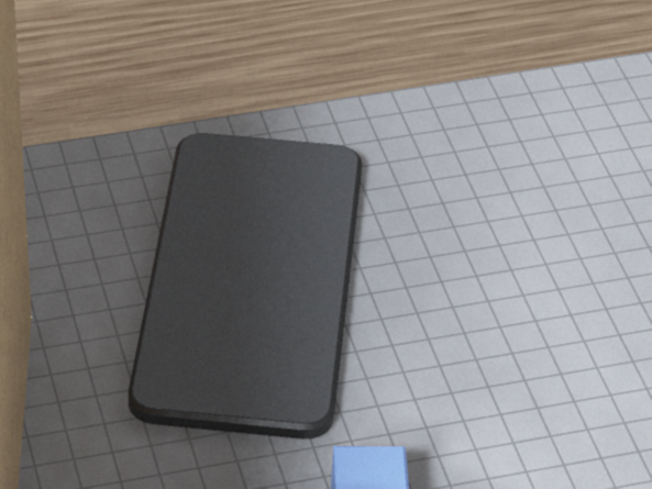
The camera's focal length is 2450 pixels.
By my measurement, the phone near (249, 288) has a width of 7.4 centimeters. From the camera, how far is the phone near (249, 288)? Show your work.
True size = 7.4 cm (given)
Endpoints: (151, 274), (346, 296)
Size in pixels = sqrt((346 - 151)^2 + (296 - 274)^2) = 196 px
Distance = focal length * true size / size in pixels = 2450 * 7.4 / 196 = 92.5 cm
